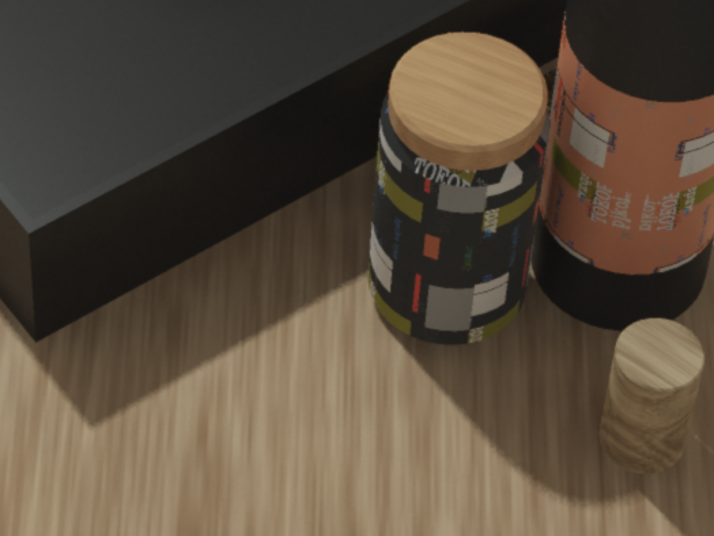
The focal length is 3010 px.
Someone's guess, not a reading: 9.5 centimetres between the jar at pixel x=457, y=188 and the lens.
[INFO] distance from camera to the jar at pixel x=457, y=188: 118.1 centimetres.
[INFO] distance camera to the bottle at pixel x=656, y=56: 114 centimetres.
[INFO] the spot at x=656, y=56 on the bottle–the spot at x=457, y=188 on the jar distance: 9.7 centimetres.
